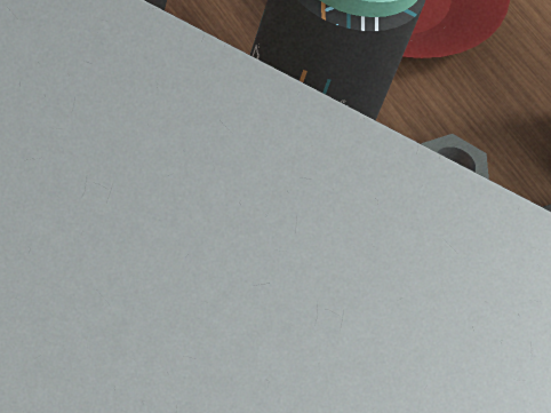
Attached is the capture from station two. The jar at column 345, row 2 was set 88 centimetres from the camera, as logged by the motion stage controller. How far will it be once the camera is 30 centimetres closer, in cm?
58
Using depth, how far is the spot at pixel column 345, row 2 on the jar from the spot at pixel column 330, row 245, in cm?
37.4
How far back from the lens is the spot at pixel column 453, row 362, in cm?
50.8
